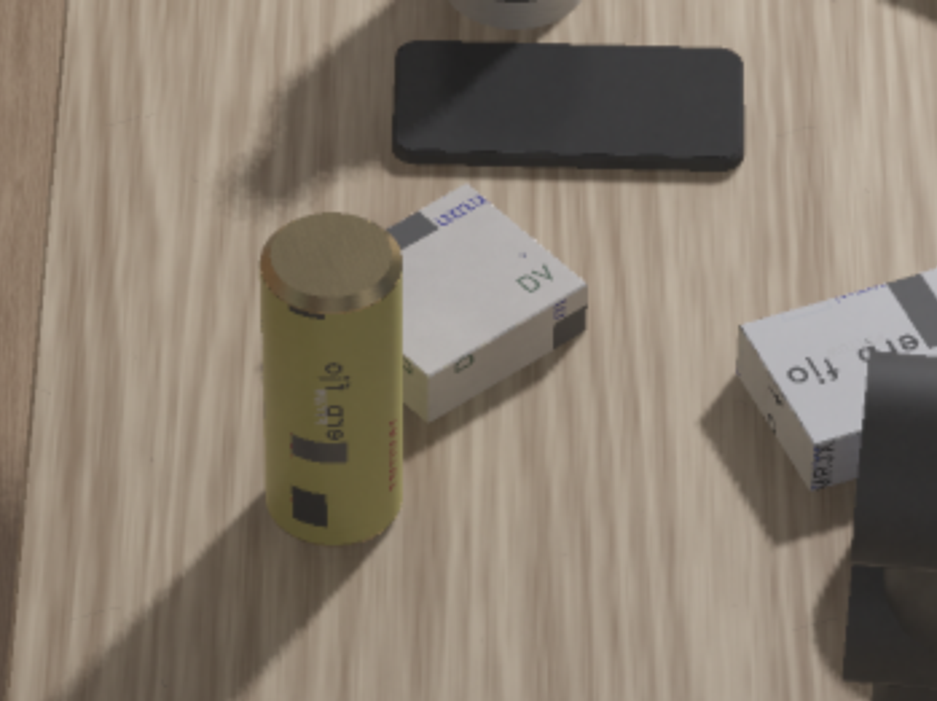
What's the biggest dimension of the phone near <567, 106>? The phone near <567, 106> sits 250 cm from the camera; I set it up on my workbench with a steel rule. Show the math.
Depth ≈ 250.0 cm (as stated)
Endpoints: (393, 101), (742, 110)
Apparent size = √((742 − 393)² + (110 − 101)²) = 349 px
Focal length ≈ 5710 px
Physical size = depth × apparent size ÷ focal length = 250.0 × 349 ÷ 5710 = 15.3 cm
